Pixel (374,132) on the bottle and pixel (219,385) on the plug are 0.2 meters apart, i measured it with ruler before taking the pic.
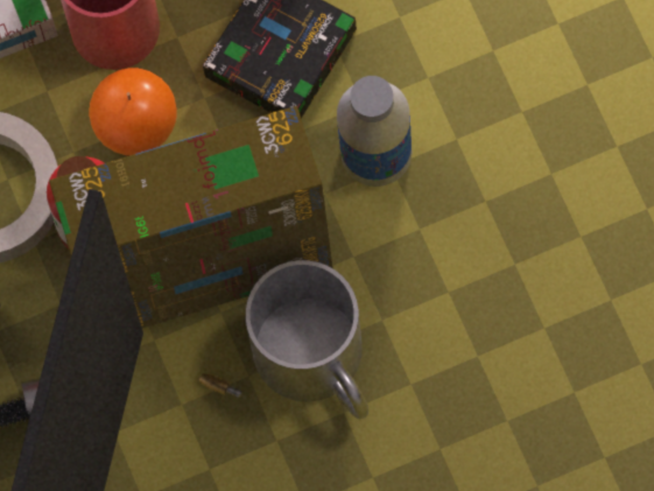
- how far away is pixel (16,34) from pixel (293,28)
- 0.2 meters
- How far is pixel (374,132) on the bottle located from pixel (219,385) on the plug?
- 0.2 meters
